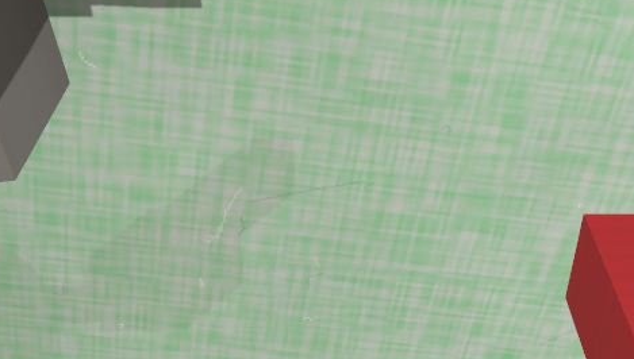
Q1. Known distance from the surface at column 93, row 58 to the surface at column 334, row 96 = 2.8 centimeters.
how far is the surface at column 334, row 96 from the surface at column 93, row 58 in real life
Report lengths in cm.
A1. 2.8 cm

